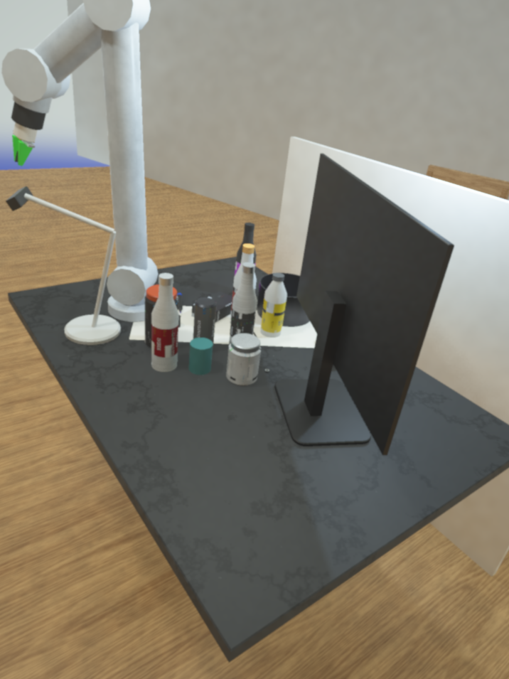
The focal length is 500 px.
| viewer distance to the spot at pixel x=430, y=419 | 111.8 centimetres |
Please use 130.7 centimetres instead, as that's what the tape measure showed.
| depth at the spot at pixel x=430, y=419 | 130.7 centimetres |
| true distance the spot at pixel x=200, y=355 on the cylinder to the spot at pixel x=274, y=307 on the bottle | 31.7 centimetres |
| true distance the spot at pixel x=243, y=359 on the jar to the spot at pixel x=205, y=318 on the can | 19 centimetres |
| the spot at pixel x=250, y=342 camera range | 131.2 centimetres |
